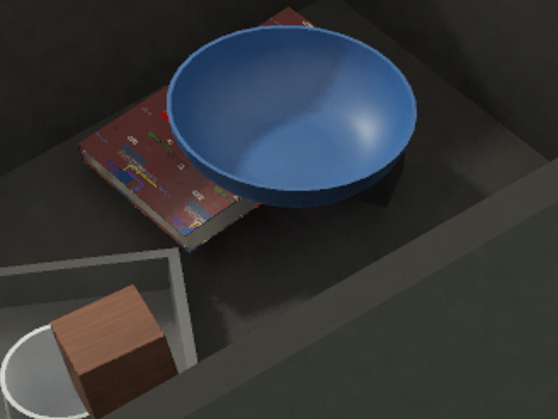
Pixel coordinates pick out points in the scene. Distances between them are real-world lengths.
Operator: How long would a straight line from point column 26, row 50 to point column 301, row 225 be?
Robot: approximately 0.24 meters
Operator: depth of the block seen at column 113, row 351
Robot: approximately 1.61 meters
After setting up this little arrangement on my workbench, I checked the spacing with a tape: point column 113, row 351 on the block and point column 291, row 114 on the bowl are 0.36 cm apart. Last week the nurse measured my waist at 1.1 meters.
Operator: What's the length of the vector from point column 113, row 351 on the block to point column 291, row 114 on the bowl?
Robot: About 0.36 meters, going by the photo. Is 0.36 cm a typo?
